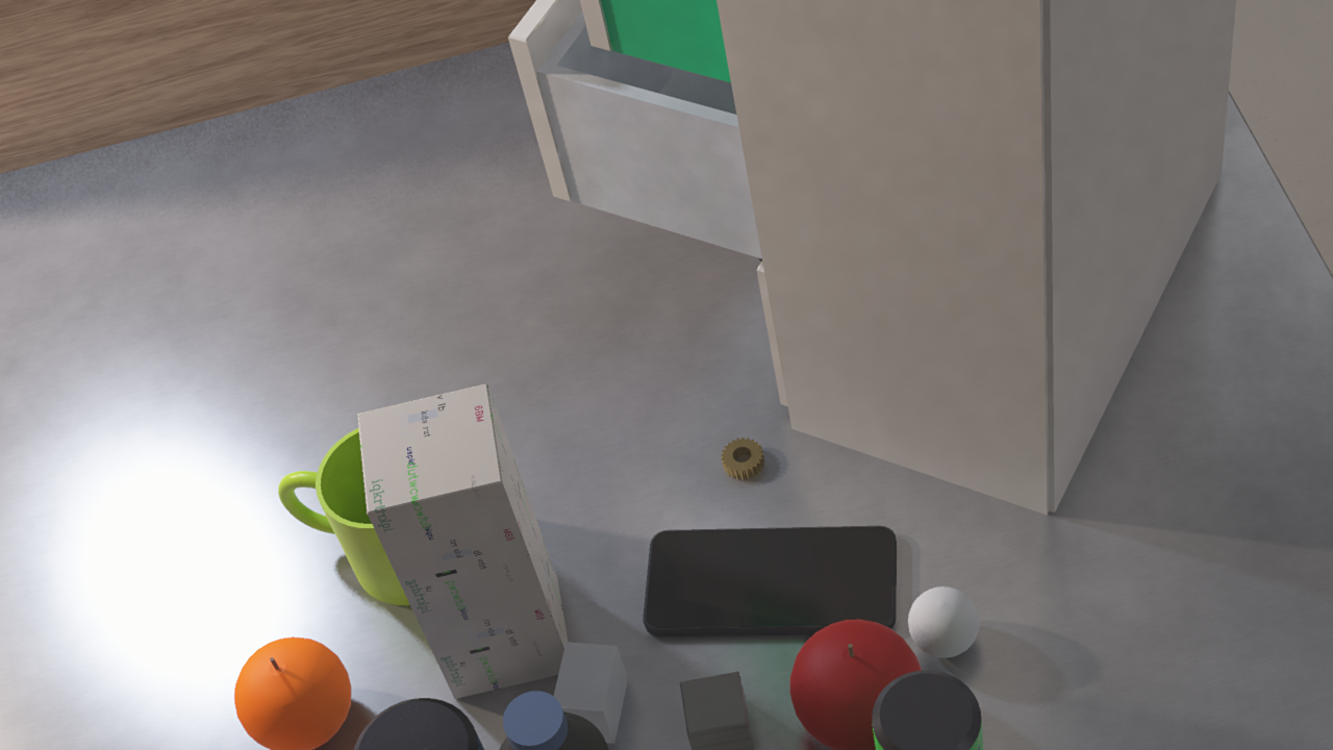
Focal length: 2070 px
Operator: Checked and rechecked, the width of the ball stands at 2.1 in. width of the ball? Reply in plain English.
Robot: Using the given value, 2.1 in.
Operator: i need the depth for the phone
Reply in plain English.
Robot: That's 66.2 in.
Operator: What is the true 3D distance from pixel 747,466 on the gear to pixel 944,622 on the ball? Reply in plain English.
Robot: Straight line: 9.7 in.
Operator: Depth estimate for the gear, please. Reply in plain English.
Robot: 69.1 in.
